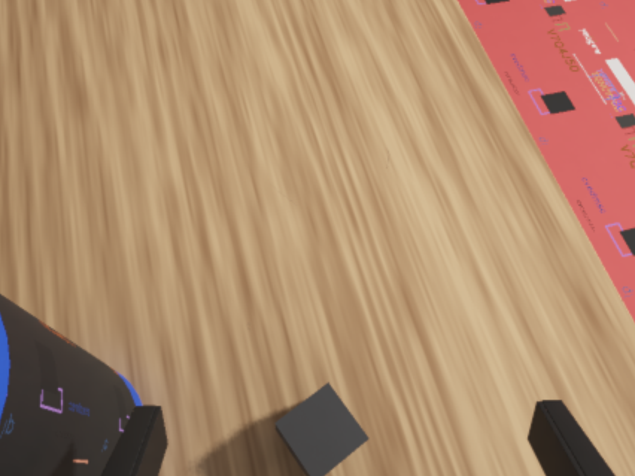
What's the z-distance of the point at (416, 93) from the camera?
Around 305 mm.
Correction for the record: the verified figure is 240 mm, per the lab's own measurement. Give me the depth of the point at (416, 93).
240 mm.
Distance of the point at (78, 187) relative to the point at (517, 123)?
Around 197 mm.
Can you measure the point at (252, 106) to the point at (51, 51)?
Around 100 mm.
